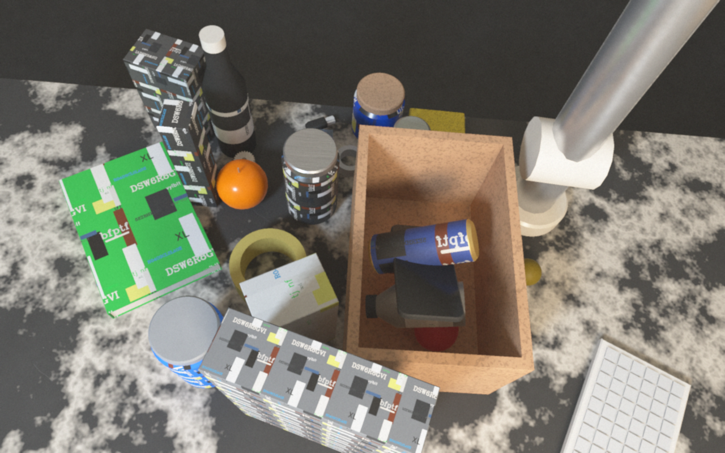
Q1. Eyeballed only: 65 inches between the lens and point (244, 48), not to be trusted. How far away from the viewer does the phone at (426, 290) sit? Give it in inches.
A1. 24.6 inches

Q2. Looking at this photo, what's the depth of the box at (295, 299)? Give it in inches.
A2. 22.7 inches

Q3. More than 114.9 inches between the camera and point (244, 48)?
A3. no

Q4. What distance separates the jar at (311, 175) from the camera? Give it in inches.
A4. 26.5 inches

